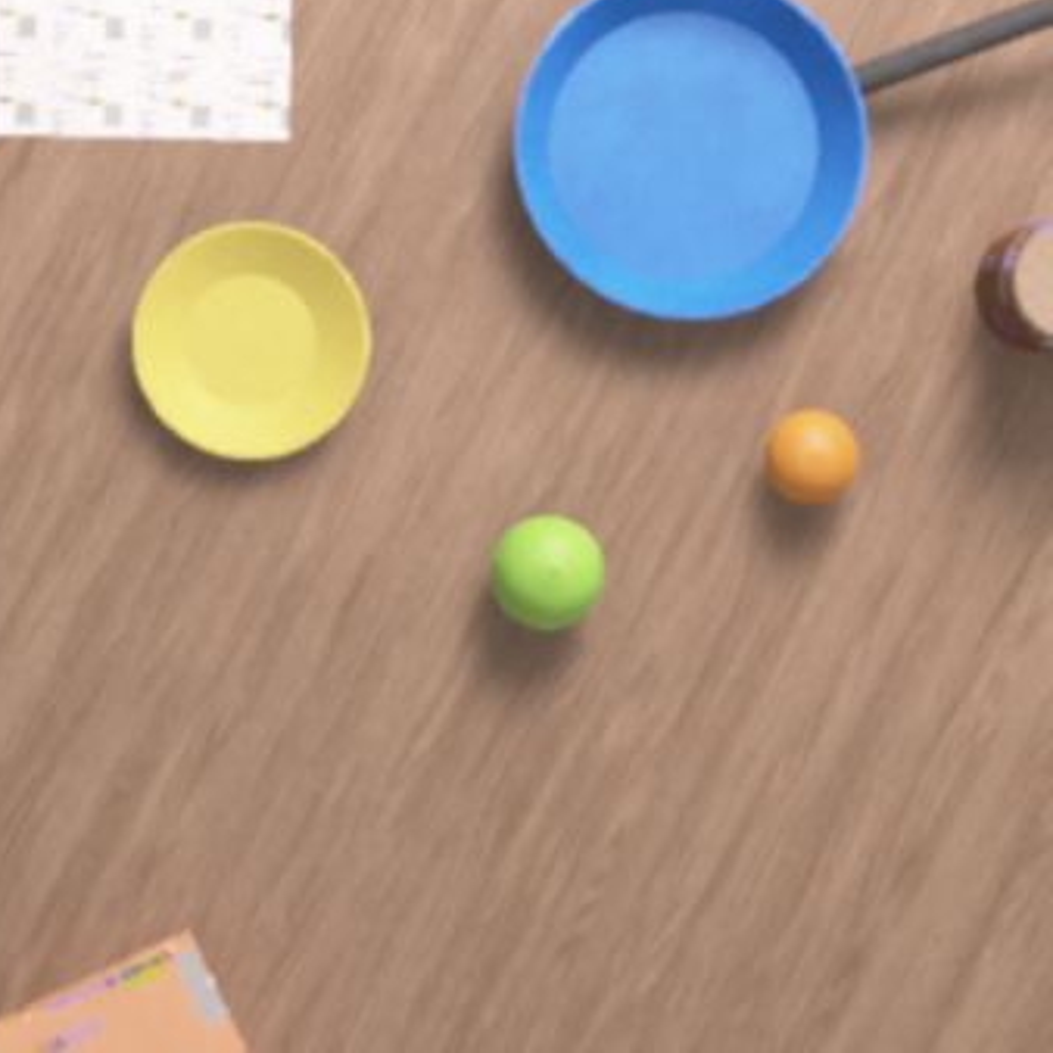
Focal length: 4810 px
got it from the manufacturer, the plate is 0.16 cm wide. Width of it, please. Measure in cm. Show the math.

0.16 cm can't be right, so I'll go by the picture.
Distance from the camera ≈ 329.4 cm
Endpoints: (135, 341), (366, 341)
Apparent size = 366 - 135 = 231 px
True size = distance from the camera · apparent size / focal length = 329.4 · 231 / 4810 = 15.8 cm
